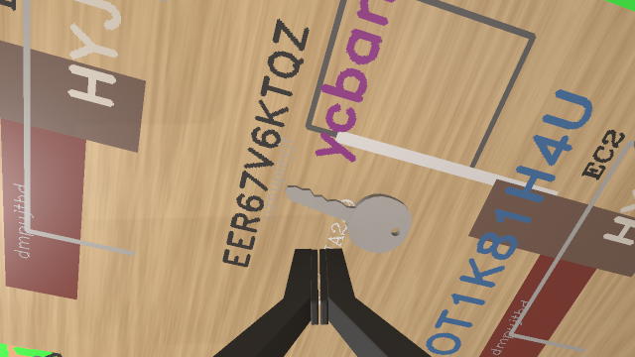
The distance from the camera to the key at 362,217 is 138 millimeters.
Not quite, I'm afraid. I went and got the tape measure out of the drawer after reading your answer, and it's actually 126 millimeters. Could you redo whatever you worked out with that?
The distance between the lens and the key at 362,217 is 126 millimeters.
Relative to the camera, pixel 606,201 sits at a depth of 130 millimeters.
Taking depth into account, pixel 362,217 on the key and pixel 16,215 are 127 millimeters apart.
